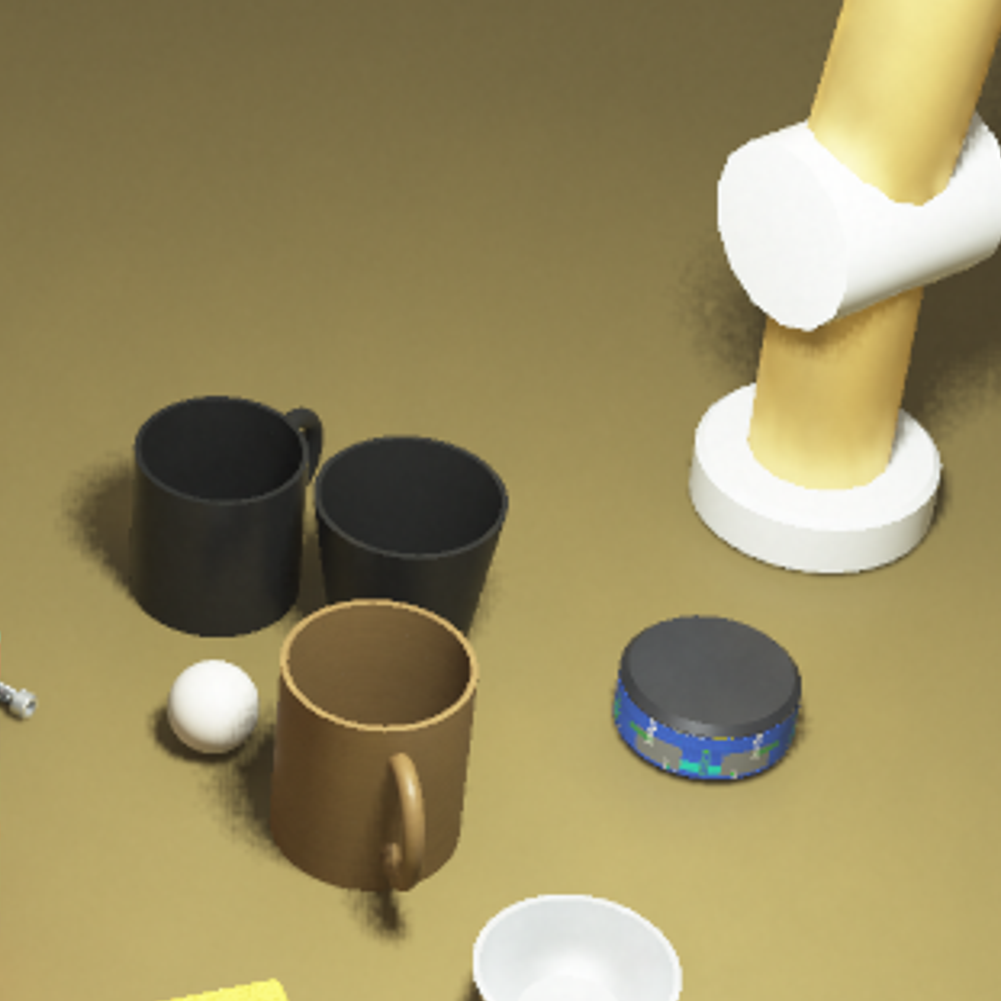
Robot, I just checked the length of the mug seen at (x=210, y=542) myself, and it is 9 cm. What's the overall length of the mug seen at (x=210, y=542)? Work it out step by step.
Physical span = 9.0 cm (as stated)
Answer: 9.0 cm
